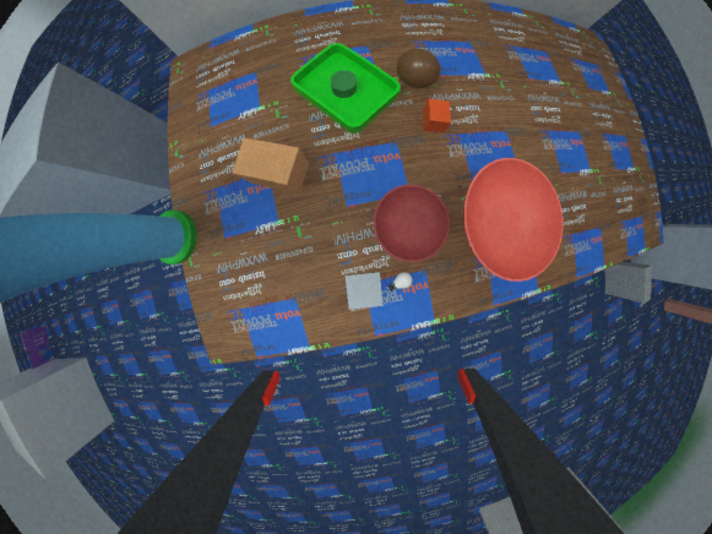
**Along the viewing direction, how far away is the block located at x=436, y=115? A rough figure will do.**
About 32 centimeters.

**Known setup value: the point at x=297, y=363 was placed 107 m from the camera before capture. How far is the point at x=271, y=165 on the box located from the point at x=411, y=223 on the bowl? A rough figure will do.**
About 21 centimeters.

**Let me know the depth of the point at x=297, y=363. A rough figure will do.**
About 107 centimeters, going by the photo. Is 107 m a typo?

